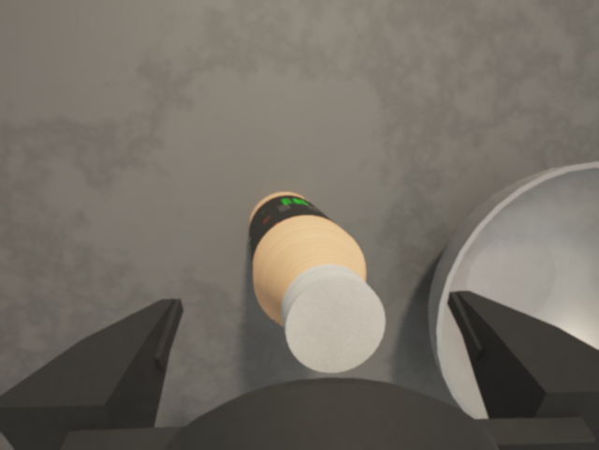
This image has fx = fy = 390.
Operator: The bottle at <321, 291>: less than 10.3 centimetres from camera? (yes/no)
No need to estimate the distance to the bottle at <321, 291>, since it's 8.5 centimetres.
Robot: yes
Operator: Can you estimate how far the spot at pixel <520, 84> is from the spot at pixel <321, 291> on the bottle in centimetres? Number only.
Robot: 17.4
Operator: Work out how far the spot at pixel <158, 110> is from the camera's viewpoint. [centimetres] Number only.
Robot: 17.2
